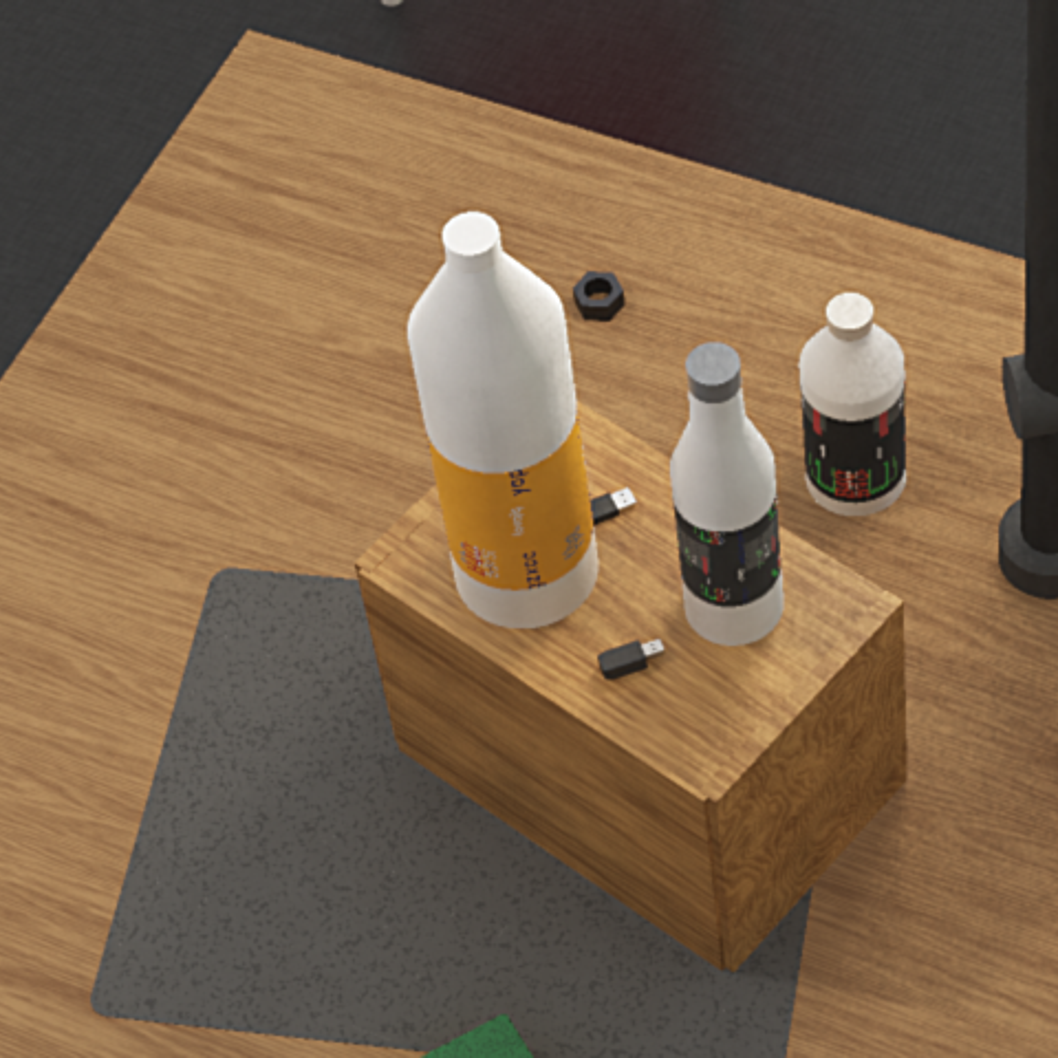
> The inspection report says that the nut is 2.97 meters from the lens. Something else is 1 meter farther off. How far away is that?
3.97 meters
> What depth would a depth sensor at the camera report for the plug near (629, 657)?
2.48 meters
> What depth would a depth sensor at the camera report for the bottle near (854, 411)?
2.74 meters
